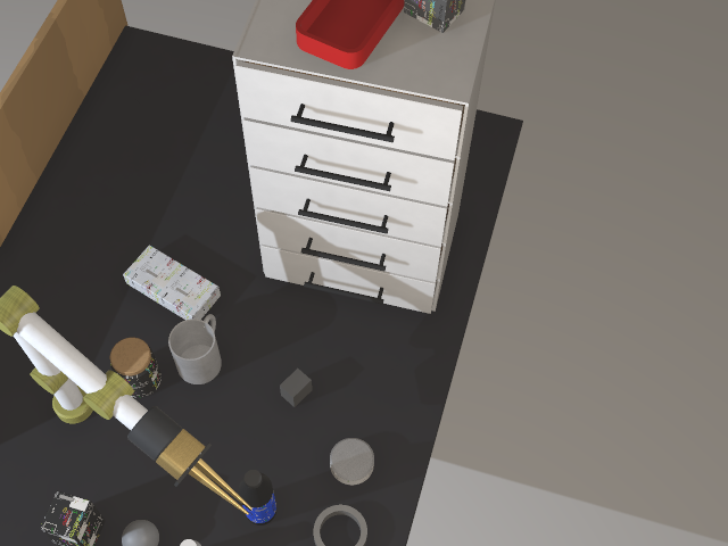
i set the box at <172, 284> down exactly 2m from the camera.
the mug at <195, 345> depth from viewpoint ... 2m
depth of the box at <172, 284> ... 2m
